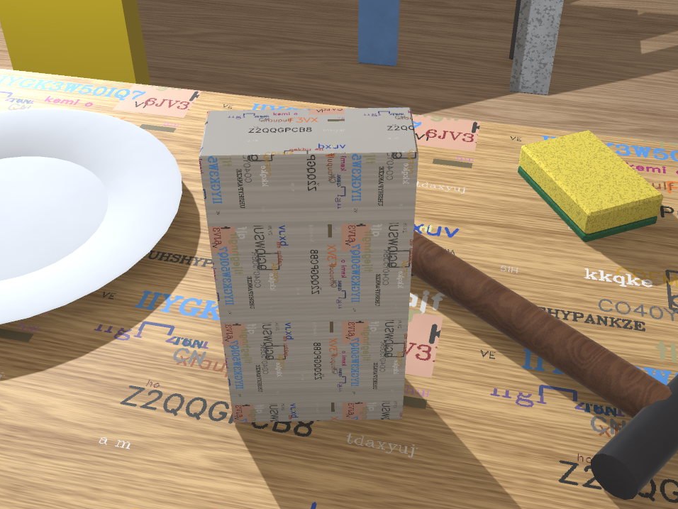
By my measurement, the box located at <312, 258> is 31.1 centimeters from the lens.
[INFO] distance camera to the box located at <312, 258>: 31.1 centimeters
